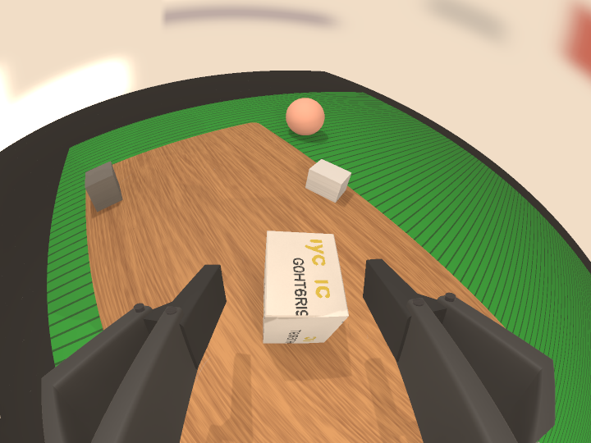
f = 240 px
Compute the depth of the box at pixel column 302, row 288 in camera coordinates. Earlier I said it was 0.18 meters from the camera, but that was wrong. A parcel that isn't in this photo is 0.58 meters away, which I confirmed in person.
It's roughly 0.13 meters from the lens.
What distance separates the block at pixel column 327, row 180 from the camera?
0.266 meters or so.
